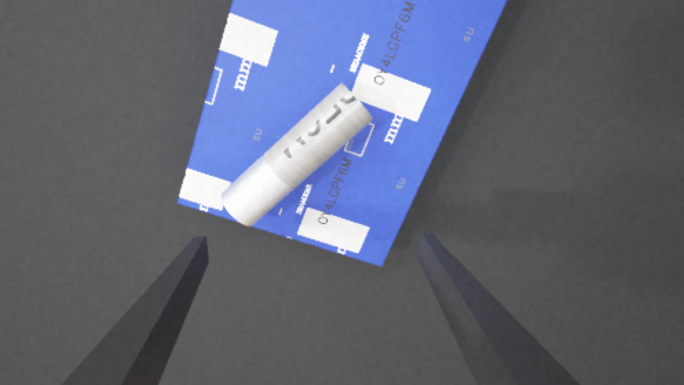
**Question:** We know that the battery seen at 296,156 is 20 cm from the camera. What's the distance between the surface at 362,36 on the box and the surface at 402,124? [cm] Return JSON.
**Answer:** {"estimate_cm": 5.3}

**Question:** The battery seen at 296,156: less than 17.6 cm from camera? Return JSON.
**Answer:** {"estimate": false}

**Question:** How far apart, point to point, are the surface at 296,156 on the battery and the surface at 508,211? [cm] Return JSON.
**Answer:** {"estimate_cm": 16.4}

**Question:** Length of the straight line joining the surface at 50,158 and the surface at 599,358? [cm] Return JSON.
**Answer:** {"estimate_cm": 43.1}

